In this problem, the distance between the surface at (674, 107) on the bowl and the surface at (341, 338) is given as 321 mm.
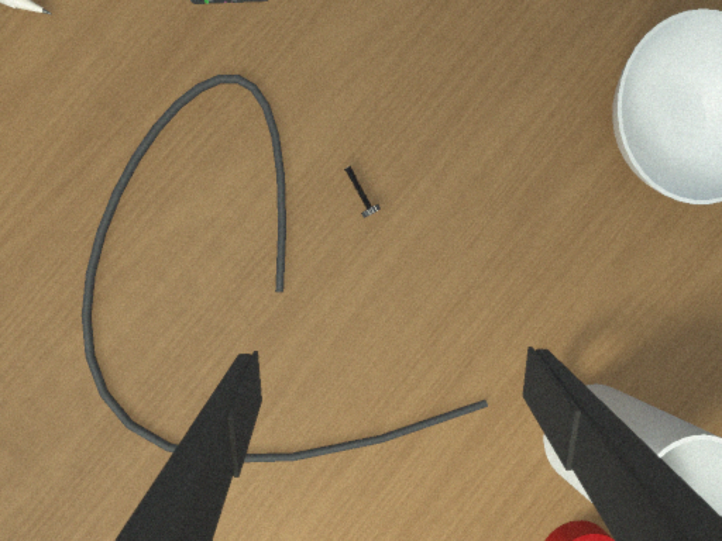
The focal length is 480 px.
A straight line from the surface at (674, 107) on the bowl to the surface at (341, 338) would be 321 mm long.
